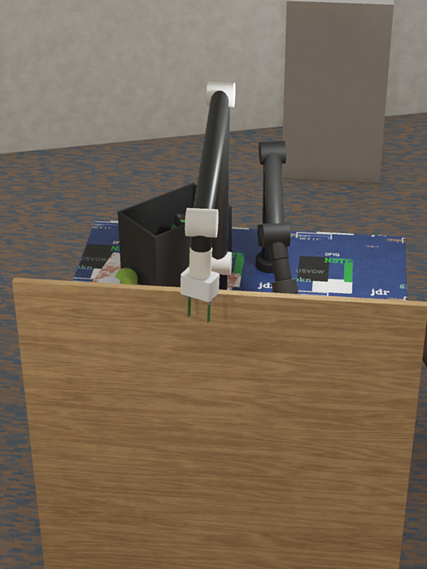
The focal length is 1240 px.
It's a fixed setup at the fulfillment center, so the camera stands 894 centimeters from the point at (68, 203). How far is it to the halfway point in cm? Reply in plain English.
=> Going by the figure you gave, it's 447 centimeters.
